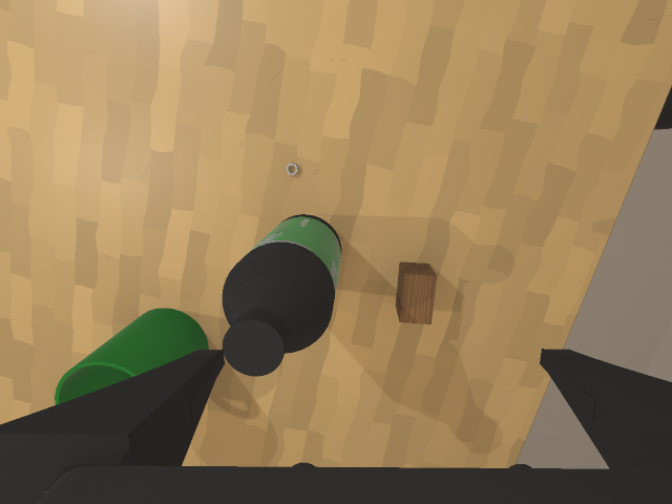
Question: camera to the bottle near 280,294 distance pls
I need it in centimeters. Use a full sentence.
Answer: In camera coordinates, the bottle near 280,294 has a depth of 20.8 centimetres.

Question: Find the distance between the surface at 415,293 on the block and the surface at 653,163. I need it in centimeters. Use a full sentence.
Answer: Going straight from the surface at 415,293 on the block to the surface at 653,163 covers 110.9 centimetres.

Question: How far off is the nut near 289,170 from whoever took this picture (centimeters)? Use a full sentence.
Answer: The distance from the camera to the nut near 289,170 is 34.7 centimetres.

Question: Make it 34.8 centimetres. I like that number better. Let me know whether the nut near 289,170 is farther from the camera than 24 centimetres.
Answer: Yes

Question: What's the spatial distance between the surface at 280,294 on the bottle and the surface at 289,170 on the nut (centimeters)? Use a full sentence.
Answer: The surface at 280,294 on the bottle and the surface at 289,170 on the nut are 16.9 centimetres apart.

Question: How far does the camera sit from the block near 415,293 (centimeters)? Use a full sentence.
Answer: In camera coordinates, the block near 415,293 has a depth of 33 centimetres.

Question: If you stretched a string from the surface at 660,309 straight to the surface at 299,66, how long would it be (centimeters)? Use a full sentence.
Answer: Measured point to point, the surface at 660,309 and the surface at 299,66 are 133.9 centimetres apart.

